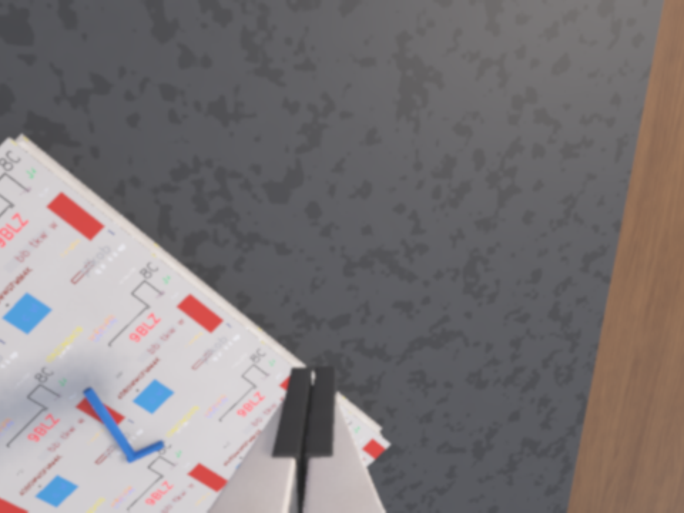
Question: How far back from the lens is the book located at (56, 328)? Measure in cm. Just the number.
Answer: 19.3

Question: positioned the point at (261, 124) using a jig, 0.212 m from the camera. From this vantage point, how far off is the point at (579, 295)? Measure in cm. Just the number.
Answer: 28.8

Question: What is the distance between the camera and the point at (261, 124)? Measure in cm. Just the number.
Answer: 21.2

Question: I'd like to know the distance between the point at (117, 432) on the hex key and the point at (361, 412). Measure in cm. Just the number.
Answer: 12.3

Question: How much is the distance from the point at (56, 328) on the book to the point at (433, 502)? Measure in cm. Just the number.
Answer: 24.1

